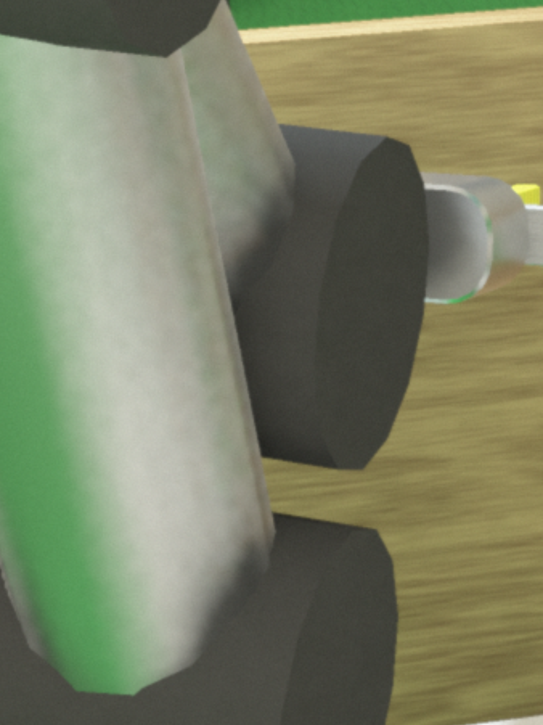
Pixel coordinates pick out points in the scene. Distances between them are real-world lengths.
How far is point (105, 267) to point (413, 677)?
81.1 cm
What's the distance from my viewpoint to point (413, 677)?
140.9 cm
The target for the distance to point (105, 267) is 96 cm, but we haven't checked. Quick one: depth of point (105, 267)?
62.8 cm
